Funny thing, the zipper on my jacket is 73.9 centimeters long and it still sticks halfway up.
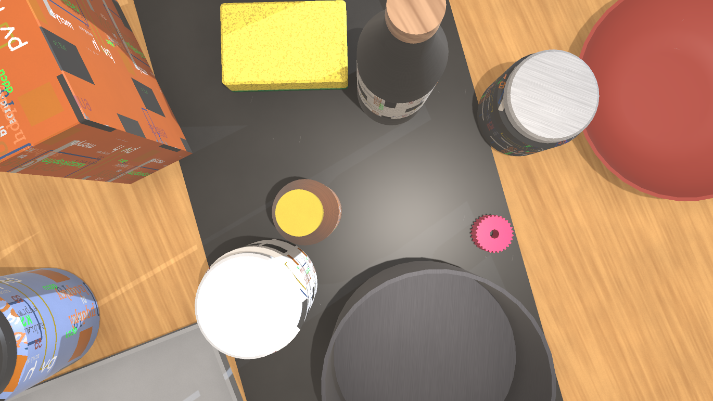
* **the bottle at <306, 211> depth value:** 38.8 centimeters.
